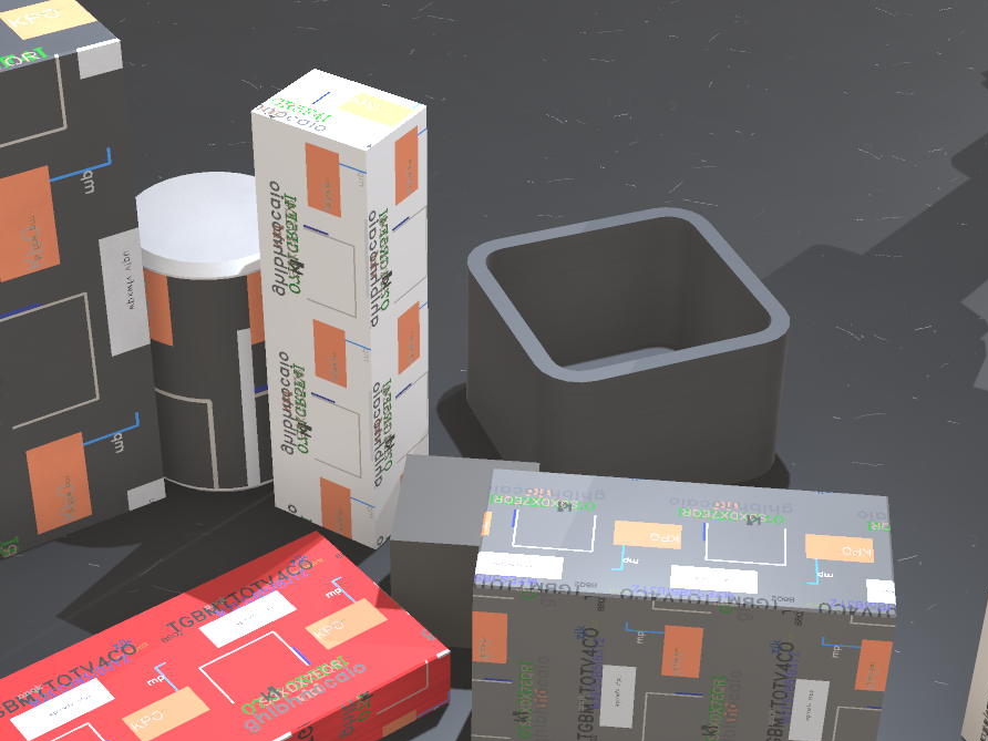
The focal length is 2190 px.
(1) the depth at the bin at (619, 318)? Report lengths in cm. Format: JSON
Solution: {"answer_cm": 95.5}
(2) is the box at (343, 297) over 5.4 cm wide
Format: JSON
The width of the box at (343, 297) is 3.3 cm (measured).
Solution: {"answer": false}
